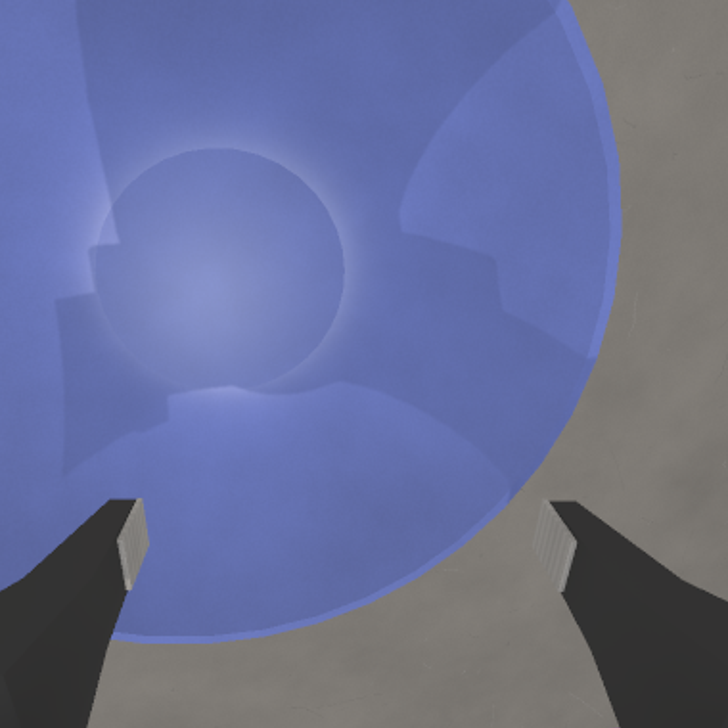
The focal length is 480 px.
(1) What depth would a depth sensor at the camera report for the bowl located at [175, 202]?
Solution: 13.8 cm
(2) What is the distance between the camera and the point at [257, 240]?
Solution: 14.9 cm
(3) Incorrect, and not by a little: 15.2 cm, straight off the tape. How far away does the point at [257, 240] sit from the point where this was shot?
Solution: 15.2 cm
